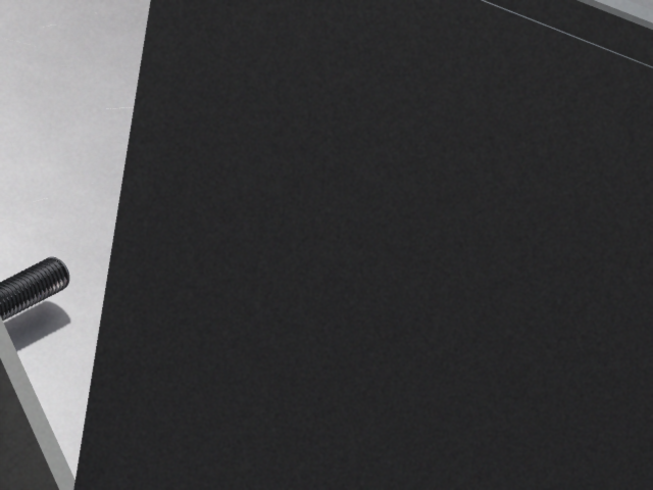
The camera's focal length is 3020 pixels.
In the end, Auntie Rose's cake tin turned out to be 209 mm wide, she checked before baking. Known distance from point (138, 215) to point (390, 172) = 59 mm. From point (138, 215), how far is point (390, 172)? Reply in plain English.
That's given as 59 mm.
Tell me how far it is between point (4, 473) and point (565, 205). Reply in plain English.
I get 355 mm.
